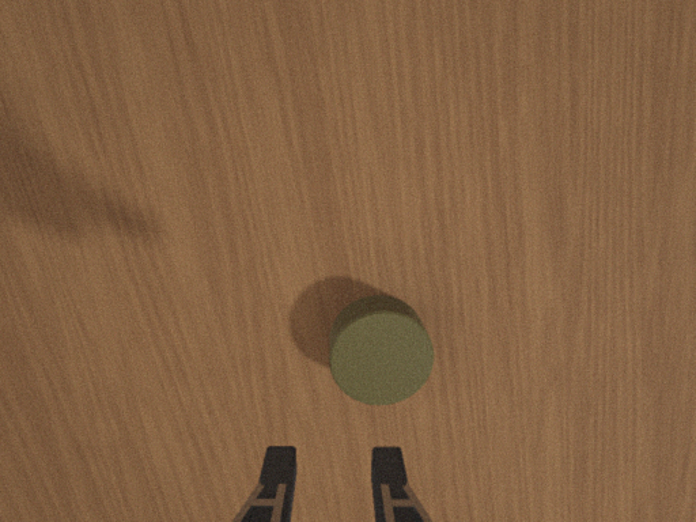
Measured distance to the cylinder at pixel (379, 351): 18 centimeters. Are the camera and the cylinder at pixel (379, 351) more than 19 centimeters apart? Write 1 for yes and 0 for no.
0
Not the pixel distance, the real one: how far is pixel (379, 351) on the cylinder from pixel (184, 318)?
9 centimeters
